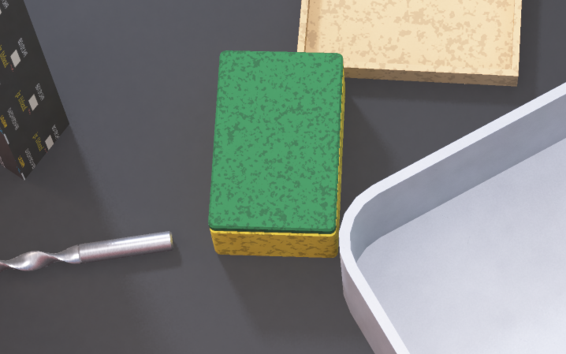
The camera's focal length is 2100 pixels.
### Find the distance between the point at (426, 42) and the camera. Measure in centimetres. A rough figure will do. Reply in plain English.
Roughly 110 centimetres from the viewpoint.

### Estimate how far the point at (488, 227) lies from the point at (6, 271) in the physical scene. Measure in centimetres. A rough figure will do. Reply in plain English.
I'd say 25 centimetres.

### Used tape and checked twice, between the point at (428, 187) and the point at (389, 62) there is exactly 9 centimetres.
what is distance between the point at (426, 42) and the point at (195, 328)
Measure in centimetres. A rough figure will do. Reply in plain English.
19 centimetres

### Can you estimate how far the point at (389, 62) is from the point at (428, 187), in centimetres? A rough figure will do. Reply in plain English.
It comes to 9 centimetres.

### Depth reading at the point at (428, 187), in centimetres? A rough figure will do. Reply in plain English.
The depth is 101 centimetres.

